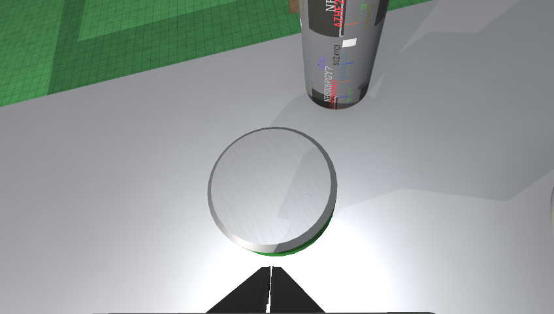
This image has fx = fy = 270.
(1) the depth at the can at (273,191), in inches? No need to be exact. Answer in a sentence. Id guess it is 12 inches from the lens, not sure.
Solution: Its depth is about 7 inches.
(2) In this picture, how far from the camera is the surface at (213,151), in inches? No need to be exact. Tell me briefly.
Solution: Somewhere near 9 inches.
